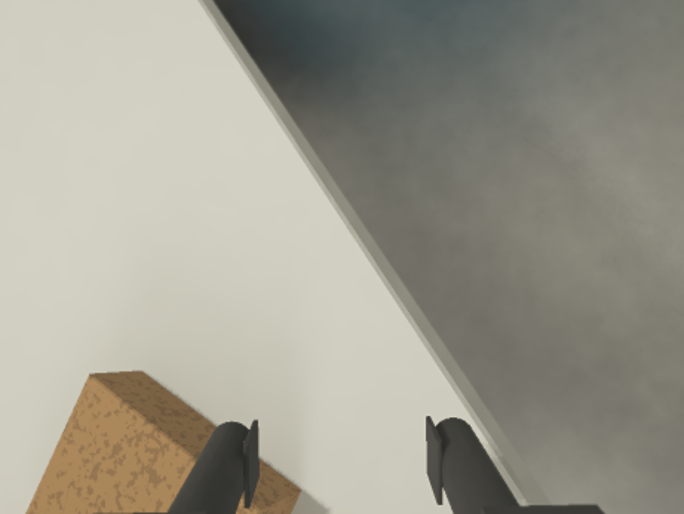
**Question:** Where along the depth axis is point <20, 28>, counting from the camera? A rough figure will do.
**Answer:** 16 inches

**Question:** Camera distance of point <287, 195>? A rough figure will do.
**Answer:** 12 inches

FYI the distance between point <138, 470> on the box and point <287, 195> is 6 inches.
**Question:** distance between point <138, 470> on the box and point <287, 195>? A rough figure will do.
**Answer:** 6 inches

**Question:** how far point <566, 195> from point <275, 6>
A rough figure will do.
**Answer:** 33 inches

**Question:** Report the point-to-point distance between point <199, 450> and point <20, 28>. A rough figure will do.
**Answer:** 14 inches

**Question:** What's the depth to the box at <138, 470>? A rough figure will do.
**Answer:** 11 inches

